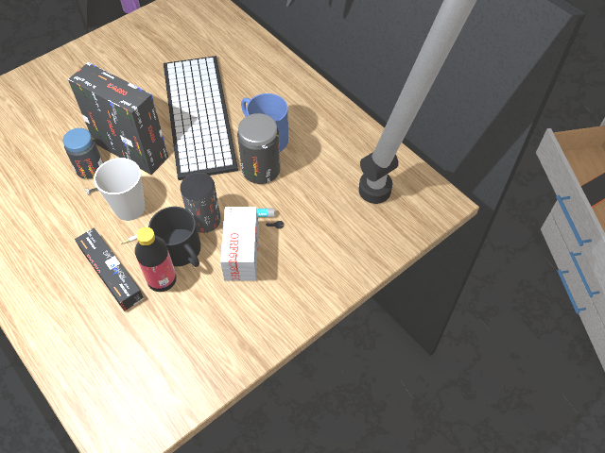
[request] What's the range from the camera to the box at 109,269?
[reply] 123 centimetres
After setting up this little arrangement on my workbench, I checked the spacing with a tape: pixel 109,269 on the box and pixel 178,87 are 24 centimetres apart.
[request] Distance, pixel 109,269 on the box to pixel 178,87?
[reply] 24 centimetres
